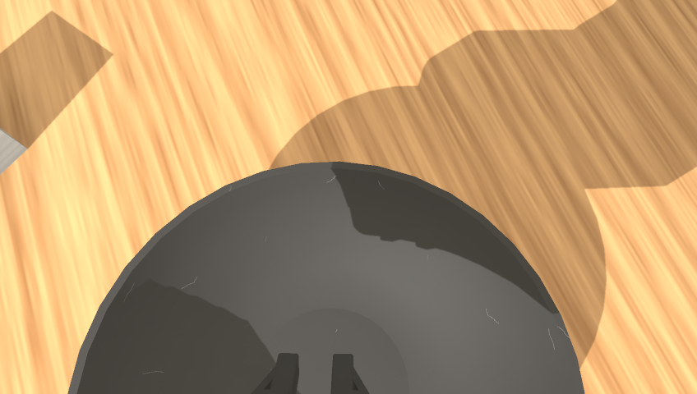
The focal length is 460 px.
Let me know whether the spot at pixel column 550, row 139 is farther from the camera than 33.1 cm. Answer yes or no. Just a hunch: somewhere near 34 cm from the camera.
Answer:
No
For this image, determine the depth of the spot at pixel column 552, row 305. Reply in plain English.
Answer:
17.5 cm from the camera.
